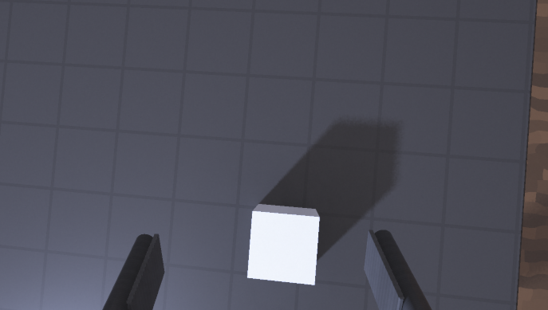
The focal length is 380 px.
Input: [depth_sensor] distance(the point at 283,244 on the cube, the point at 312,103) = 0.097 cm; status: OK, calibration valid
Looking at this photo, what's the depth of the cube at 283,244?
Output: Roughly 0.217 m.
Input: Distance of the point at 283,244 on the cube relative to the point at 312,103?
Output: That 0.097 cm doesn't fit this picture. I'd estimate 0.097 m.
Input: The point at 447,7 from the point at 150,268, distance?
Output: Roughly 0.242 m.
